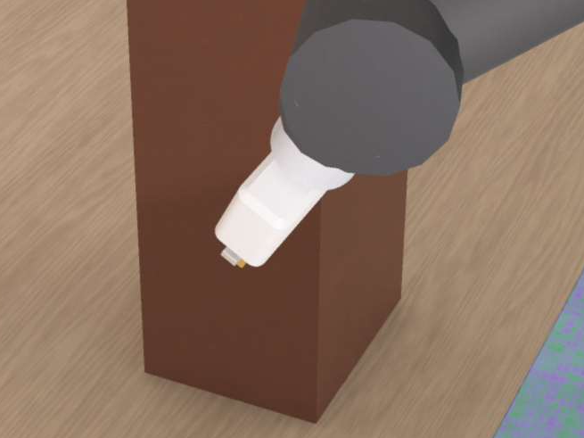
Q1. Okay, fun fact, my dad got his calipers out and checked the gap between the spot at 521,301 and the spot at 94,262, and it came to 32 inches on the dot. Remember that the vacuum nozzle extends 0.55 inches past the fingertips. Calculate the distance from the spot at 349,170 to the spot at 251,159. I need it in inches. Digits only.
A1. 60.1

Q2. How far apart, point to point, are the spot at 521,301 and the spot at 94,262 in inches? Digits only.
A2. 32

